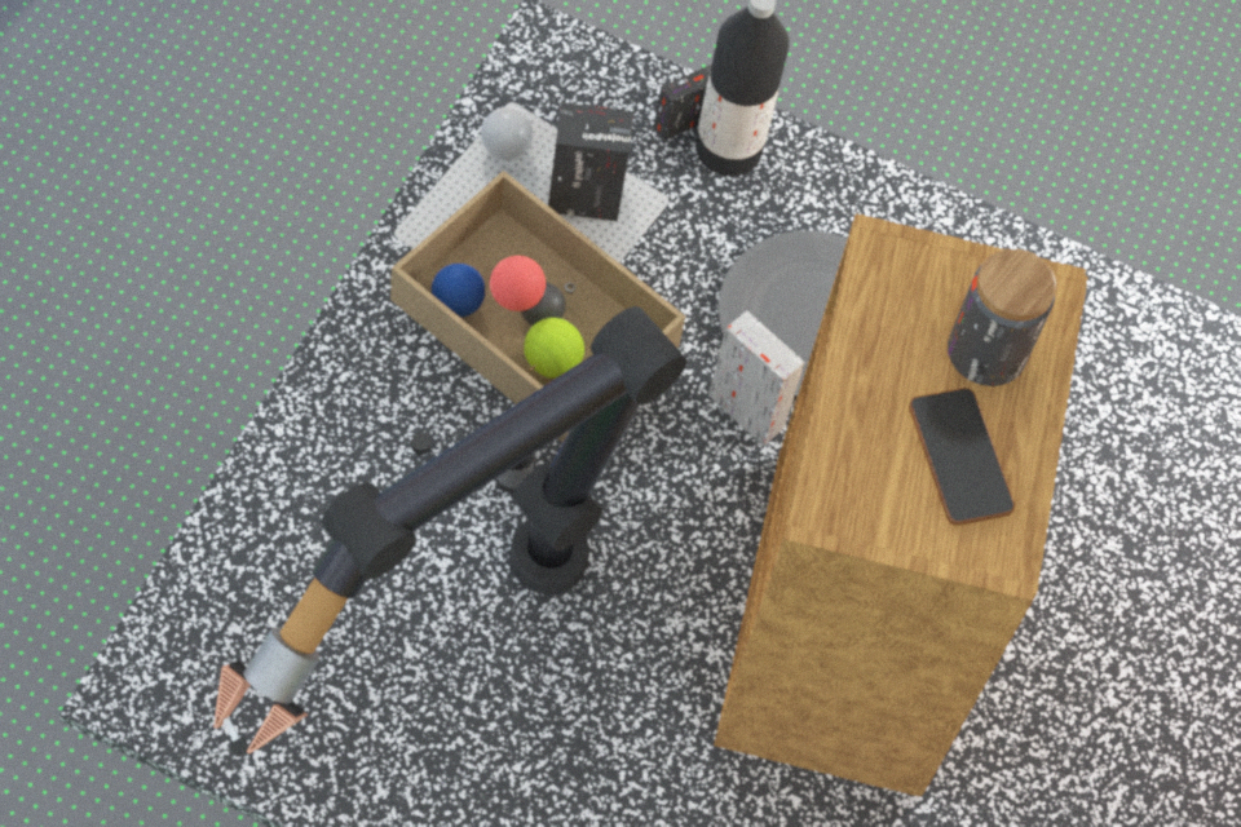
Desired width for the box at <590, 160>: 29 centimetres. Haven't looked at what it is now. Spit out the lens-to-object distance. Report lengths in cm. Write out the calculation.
Physical size ≈ 8.9 cm
Endpoints: (553, 157), (625, 166)
Apparent size = sqrt((625 - 553)^2 + (166 - 157)^2) = 73 px
Focal length ≈ 2570 px
Depth = focal length * physical size / apparent size = 2570 * 8.9 / 73 = 313.3 cm
